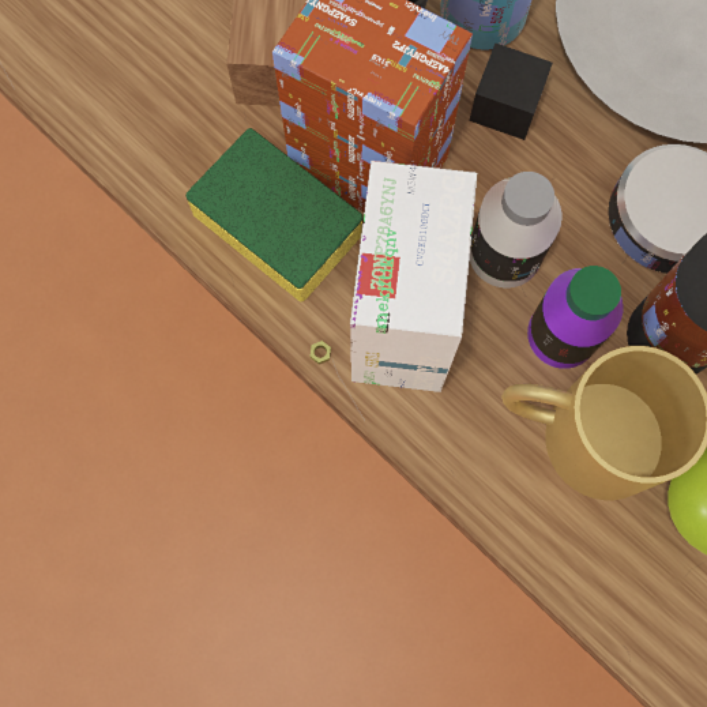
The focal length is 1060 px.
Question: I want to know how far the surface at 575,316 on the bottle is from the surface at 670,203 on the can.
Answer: About 134 millimetres.

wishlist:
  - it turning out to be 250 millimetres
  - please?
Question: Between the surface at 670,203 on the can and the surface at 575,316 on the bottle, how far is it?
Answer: Straight line: 134 millimetres.

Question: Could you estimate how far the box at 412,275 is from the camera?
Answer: I'd say 564 millimetres.

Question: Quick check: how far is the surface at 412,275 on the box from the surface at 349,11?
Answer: 154 millimetres or so.

